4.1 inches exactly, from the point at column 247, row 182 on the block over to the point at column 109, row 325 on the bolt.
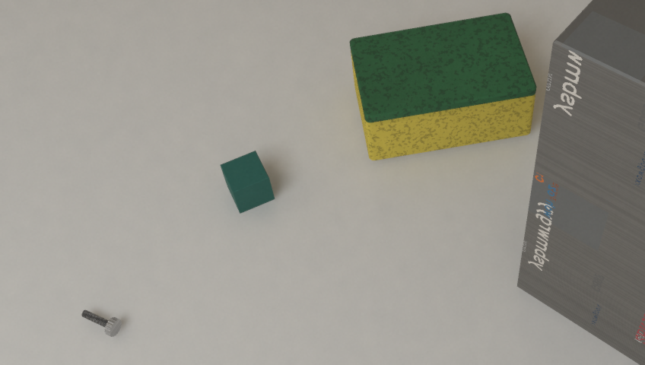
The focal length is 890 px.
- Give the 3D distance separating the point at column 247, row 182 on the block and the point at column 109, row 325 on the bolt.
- 4.1 inches
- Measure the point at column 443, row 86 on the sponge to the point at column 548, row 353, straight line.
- 5.9 inches
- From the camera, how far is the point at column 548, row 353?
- 16.9 inches
